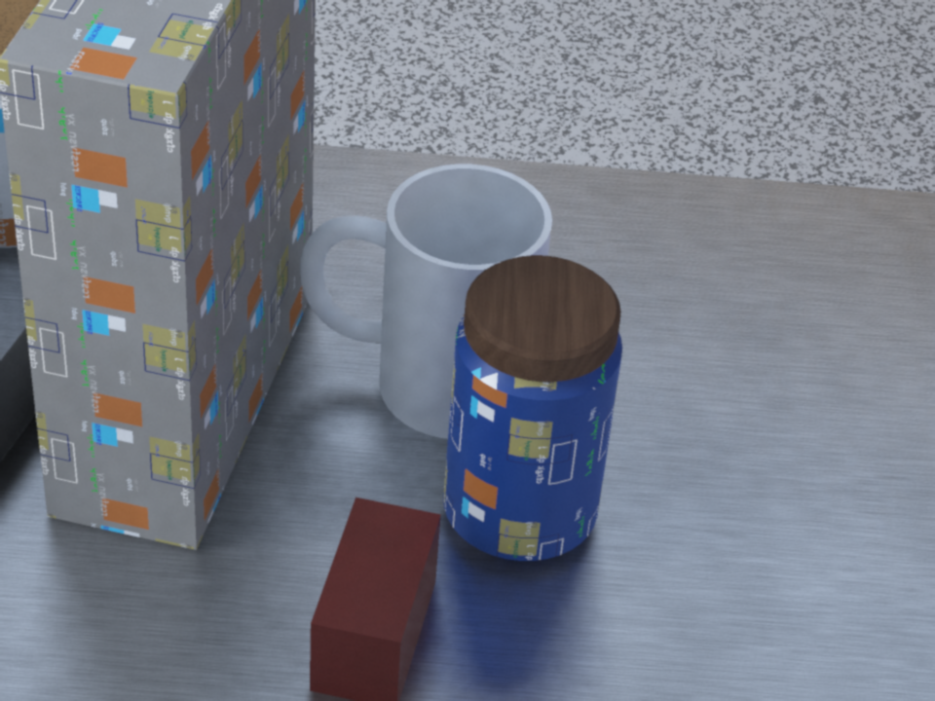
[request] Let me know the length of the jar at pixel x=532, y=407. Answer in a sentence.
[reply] The true length of the jar at pixel x=532, y=407, not its pixel size, is 4.9 inches.
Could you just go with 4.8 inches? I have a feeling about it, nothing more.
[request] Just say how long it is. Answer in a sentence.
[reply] The longest visible dimension of the jar at pixel x=532, y=407 is 4.9 inches.
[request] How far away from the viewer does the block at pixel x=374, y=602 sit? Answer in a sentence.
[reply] Relative to the camera, the block at pixel x=374, y=602 sits at a depth of 30.8 inches.
